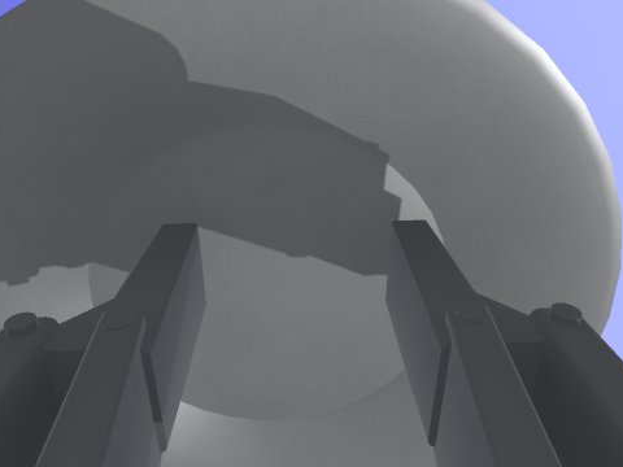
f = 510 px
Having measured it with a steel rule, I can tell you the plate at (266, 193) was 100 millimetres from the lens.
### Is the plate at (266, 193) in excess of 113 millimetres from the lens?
no

